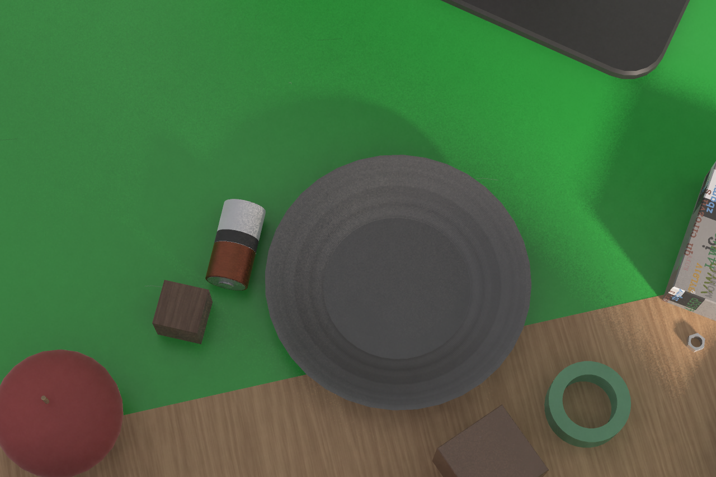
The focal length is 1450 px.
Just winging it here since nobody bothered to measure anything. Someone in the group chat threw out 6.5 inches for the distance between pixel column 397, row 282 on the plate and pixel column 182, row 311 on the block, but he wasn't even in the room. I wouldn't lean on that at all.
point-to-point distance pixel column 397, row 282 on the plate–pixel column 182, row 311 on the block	5.2 inches
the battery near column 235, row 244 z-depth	34 inches
